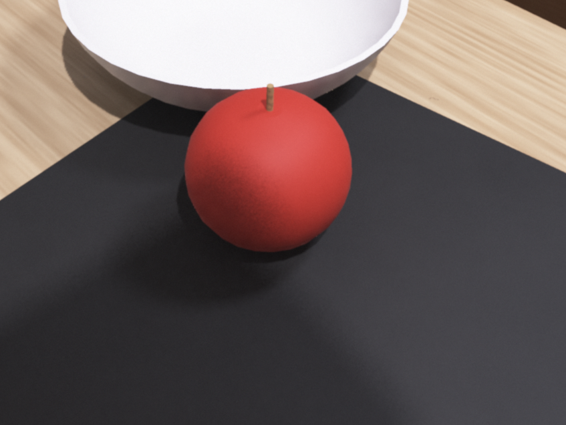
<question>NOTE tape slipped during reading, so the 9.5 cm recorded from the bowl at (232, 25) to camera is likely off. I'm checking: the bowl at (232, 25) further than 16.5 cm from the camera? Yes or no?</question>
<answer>yes</answer>
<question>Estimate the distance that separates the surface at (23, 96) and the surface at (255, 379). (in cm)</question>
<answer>18.6</answer>
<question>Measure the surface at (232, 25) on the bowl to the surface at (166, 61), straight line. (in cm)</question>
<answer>4.5</answer>
